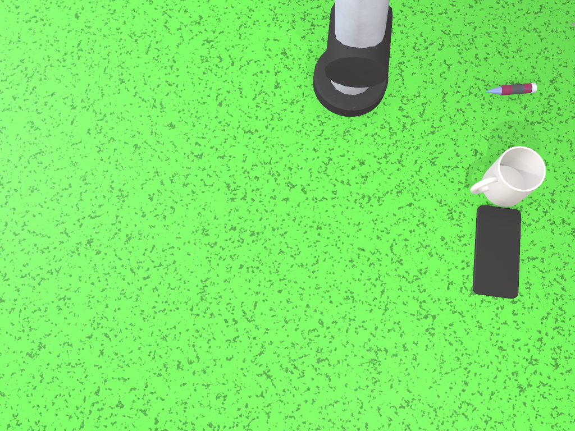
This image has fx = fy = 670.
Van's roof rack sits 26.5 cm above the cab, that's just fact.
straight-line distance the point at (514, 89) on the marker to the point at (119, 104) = 69.5 cm
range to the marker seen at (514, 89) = 117.1 cm
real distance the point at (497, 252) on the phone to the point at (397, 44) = 41.5 cm
